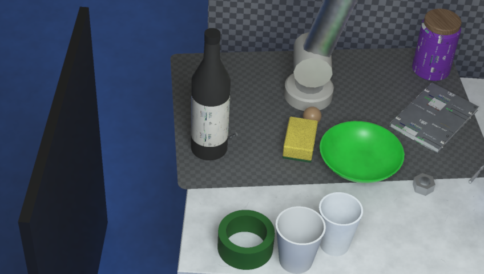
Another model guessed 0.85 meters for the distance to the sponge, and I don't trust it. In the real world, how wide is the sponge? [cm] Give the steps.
Distance from the camera ≈ 189.1 cm
Edge pixels: (285, 137), (314, 141)
Size in the image = √((314 - 285)² + (141 - 137)²) = 29 px
Focal length ≈ 920 px
Real size = distance from the camera · size in the image / focal length = 189.1 · 29 / 920 = 6.0 cm
